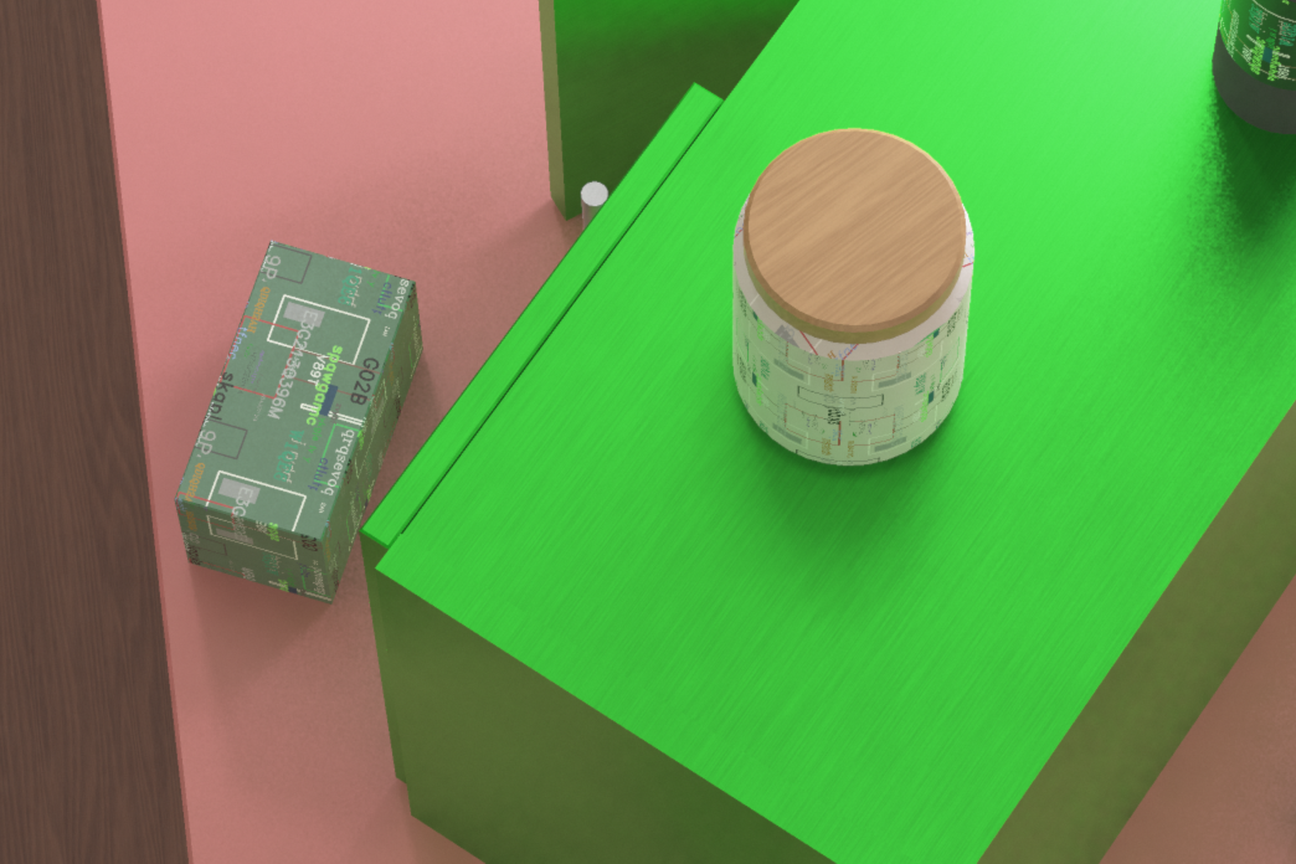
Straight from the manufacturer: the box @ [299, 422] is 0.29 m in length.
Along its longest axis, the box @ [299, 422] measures 0.29 m.
